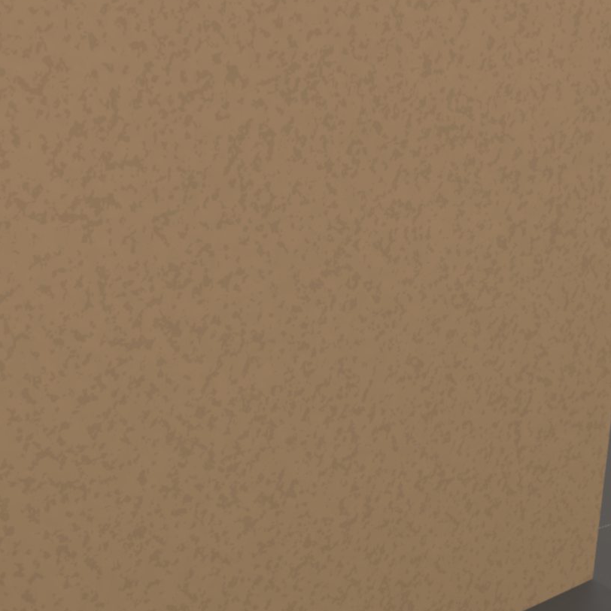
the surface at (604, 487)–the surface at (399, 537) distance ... 107 mm
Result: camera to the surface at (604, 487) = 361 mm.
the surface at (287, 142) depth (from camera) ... 226 mm
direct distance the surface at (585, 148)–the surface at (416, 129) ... 46 mm
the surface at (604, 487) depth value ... 361 mm
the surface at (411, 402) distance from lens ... 262 mm
